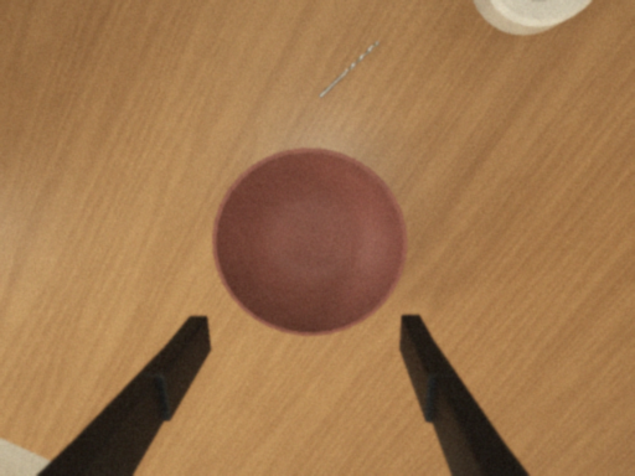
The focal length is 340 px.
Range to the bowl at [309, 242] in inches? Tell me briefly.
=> 11.2 inches or so.
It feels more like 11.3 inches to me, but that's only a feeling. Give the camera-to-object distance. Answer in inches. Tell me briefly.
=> 11.2 inches.
